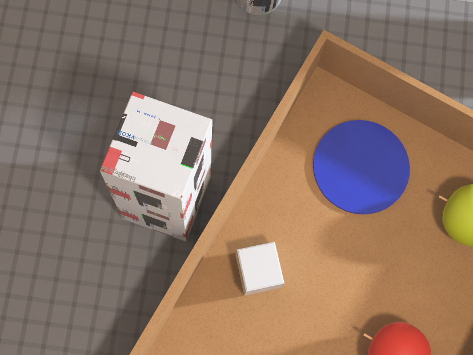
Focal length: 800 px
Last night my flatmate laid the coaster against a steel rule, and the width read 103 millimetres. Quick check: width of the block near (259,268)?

40 millimetres wide.

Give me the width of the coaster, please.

103 millimetres

